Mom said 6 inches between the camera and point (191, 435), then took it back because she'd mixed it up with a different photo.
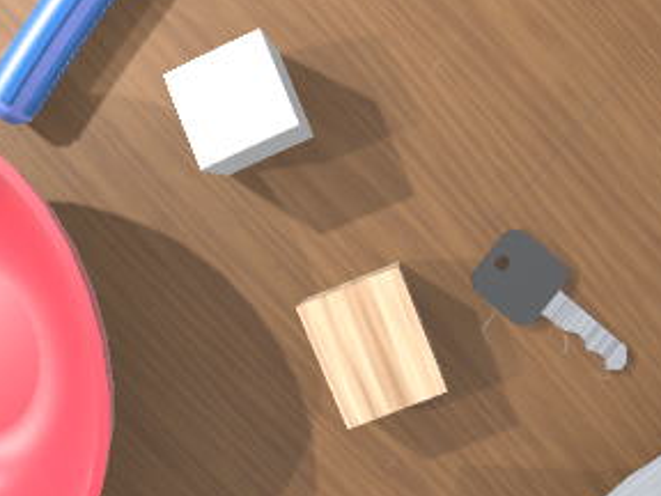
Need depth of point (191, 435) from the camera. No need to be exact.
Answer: 8 inches
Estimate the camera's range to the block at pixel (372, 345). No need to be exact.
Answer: 7 inches
